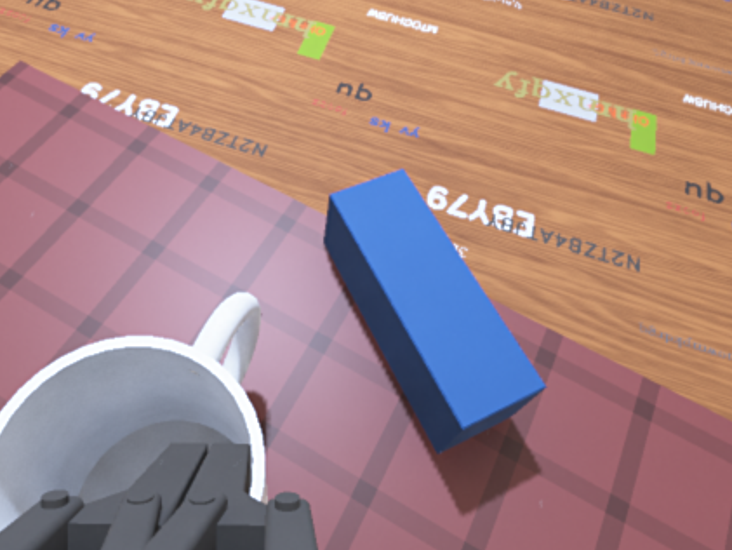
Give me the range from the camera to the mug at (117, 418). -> 23.3 cm
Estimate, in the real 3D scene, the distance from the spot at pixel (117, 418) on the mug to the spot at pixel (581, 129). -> 29.7 cm
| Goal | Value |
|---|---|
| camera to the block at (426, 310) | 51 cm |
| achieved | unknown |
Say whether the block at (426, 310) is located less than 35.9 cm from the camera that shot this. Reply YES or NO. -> YES
